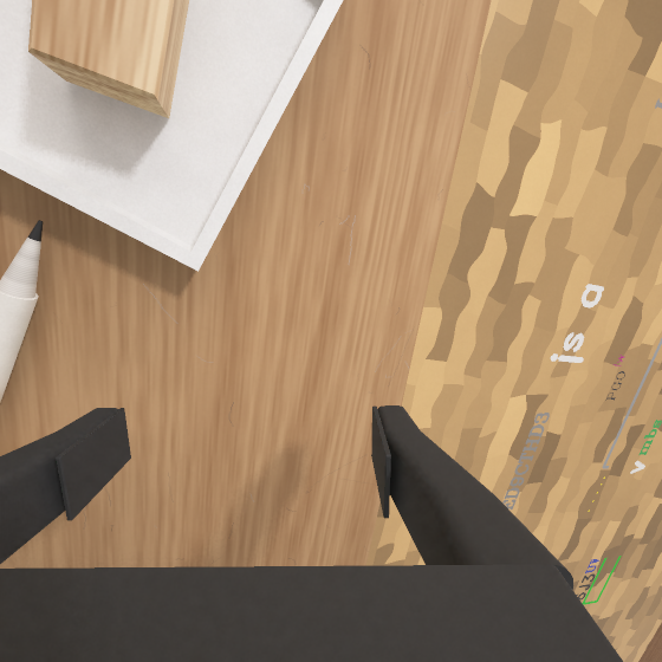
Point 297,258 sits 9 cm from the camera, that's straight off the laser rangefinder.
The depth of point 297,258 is 9 cm.
